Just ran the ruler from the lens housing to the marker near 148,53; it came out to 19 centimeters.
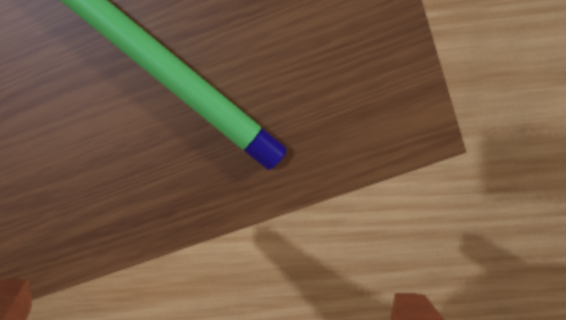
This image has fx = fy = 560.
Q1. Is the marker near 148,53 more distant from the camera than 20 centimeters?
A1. no

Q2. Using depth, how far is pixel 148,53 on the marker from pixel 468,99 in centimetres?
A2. 11 centimeters

